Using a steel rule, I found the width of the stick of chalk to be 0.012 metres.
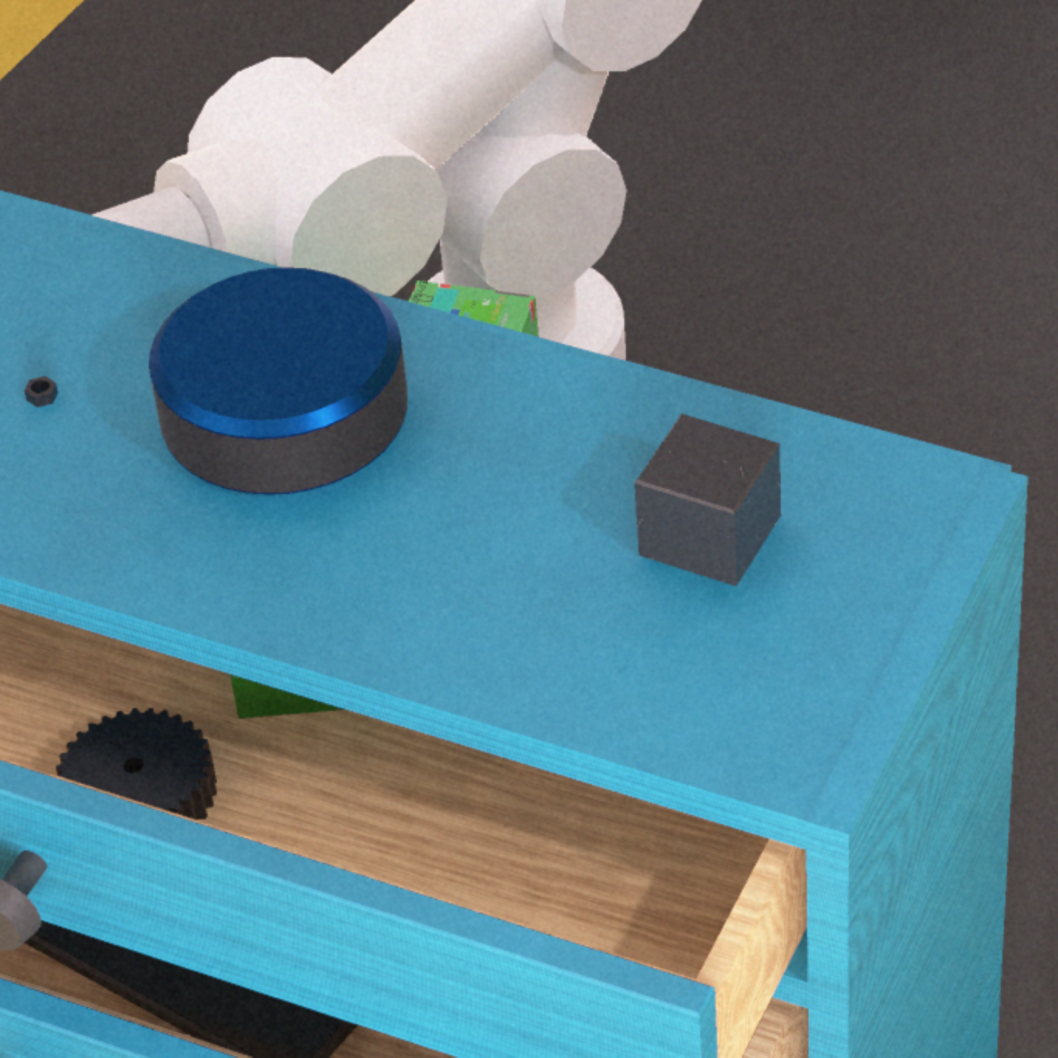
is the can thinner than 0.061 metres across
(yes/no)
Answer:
No.
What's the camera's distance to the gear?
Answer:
1.148 metres.
